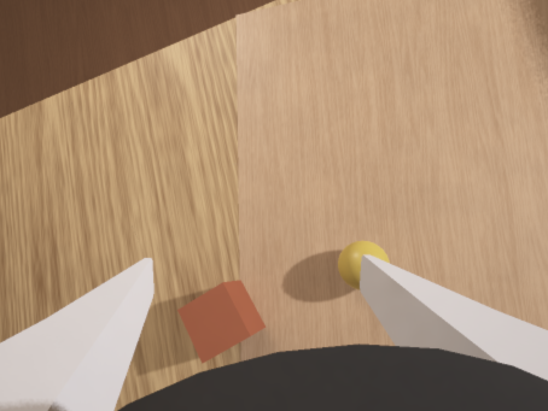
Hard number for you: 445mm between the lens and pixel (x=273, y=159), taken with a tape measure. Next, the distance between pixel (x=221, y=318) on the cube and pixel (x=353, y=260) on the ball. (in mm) 137mm
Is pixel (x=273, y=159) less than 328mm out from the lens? nope
